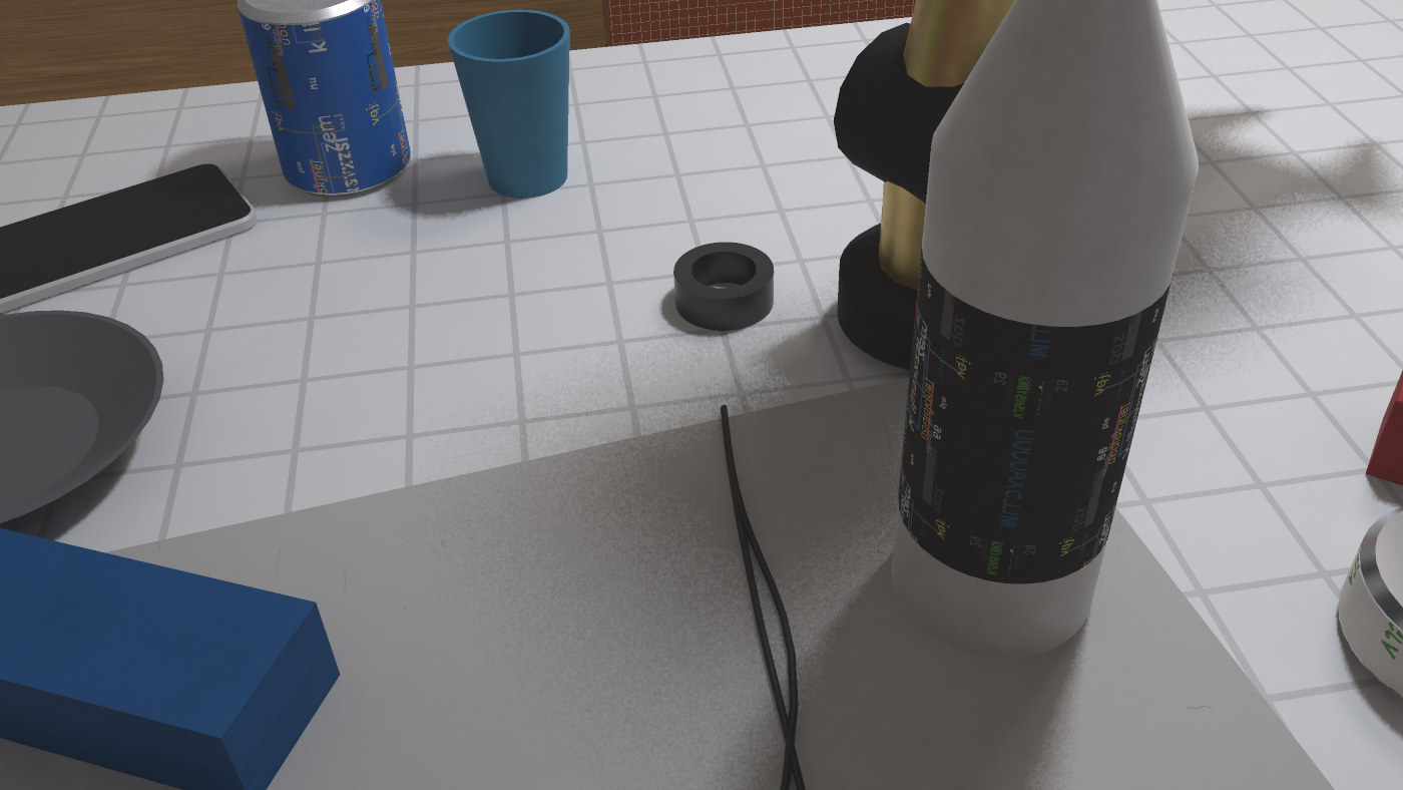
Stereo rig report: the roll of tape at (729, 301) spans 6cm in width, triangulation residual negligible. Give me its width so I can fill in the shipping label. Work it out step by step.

True span = 6.0 cm (your figure)
Answer: 6.0 cm
